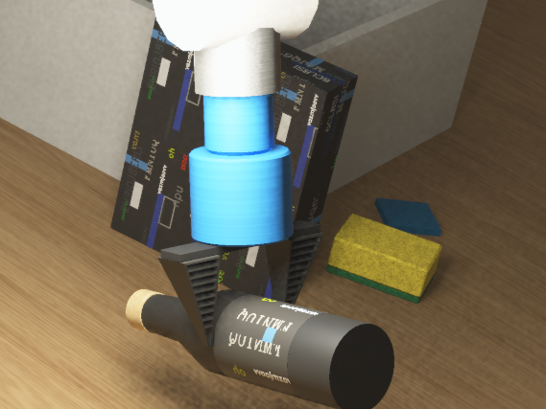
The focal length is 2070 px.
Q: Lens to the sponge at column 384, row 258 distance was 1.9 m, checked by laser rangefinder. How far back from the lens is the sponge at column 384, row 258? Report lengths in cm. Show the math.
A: Distance ~ 190.0 cm (your figure)
Answer: 190.0 cm
